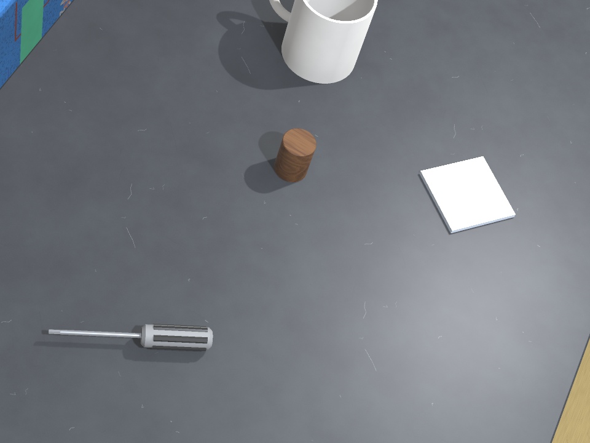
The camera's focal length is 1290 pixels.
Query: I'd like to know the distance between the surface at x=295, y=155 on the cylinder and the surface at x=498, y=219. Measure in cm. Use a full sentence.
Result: Measured point to point, the surface at x=295, y=155 on the cylinder and the surface at x=498, y=219 are 22.1 centimetres apart.
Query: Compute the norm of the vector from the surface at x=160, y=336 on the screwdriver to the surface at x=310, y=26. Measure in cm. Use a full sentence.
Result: The 3D distance between the surface at x=160, y=336 on the screwdriver and the surface at x=310, y=26 comes to 36.3 centimetres.
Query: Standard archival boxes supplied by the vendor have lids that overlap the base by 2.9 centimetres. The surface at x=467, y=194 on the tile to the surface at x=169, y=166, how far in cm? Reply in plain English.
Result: Straight-line distance, the surface at x=467, y=194 on the tile to the surface at x=169, y=166: 30.1 centimetres.
